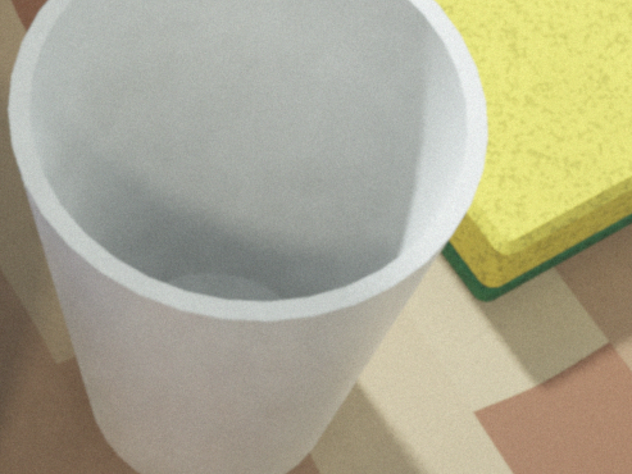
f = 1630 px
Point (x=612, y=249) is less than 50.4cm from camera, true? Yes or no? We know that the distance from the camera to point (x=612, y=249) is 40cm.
yes
